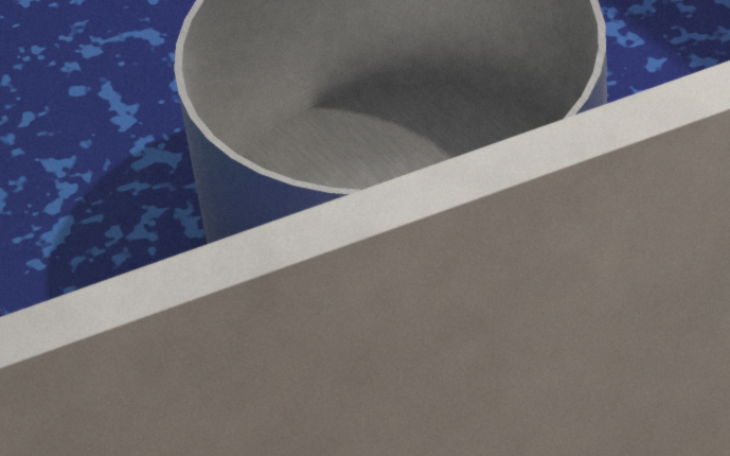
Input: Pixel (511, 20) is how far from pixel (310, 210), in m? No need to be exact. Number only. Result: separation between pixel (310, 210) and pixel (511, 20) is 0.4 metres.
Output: 0.4
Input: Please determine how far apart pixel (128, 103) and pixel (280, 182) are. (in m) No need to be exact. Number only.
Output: 0.2
